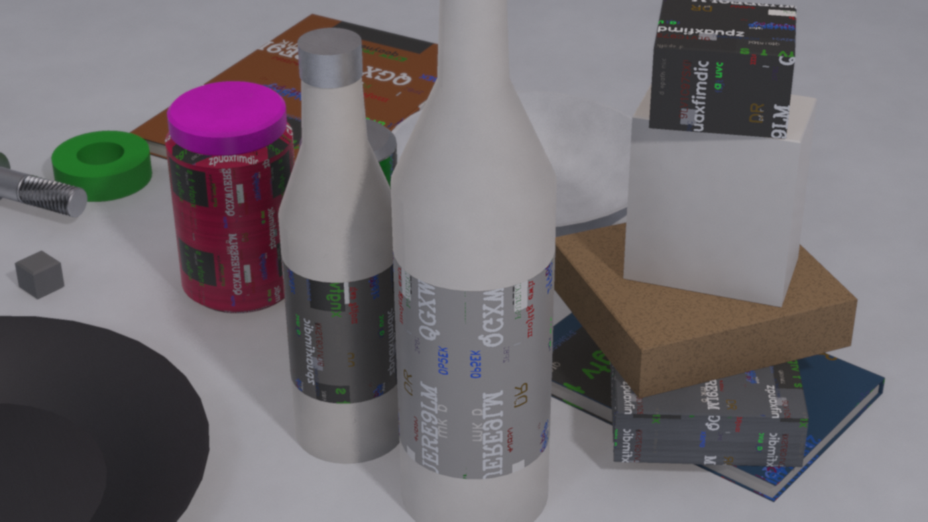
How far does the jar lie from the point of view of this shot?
95.7 centimetres
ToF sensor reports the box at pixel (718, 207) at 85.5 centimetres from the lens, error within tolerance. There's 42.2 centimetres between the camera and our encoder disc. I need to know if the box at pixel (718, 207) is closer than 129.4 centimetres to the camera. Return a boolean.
true
